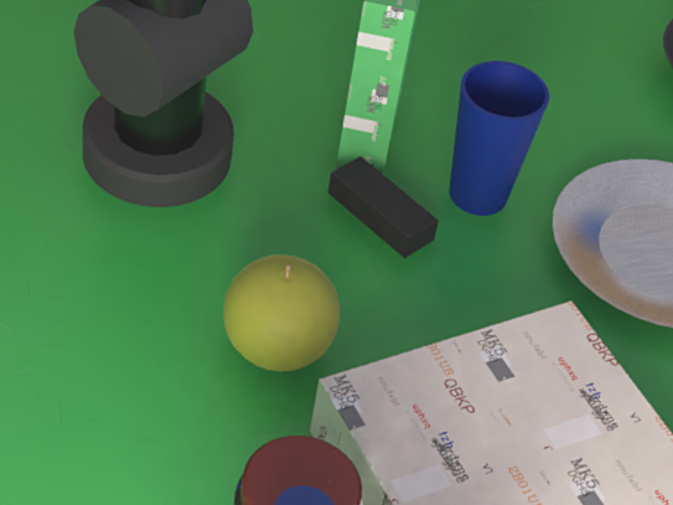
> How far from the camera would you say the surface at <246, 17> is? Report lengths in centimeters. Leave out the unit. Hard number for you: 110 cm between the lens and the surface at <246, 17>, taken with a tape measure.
110
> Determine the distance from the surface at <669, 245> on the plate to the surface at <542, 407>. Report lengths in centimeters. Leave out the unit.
24.2
